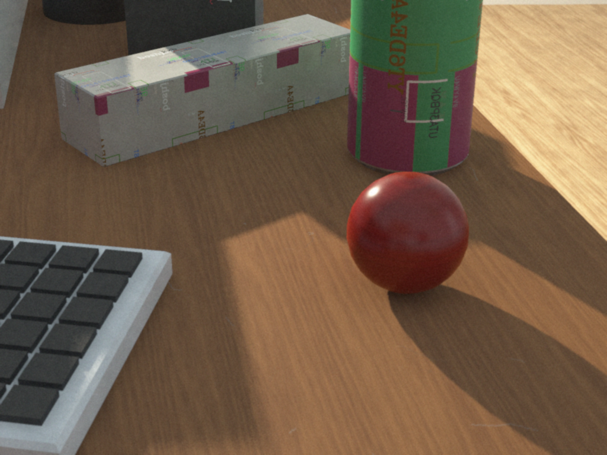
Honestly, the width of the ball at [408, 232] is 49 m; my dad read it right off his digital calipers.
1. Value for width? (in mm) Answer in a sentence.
About 49mm, going by the photo. Is 49 m a typo?
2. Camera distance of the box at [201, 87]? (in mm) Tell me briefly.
567mm, roughly.
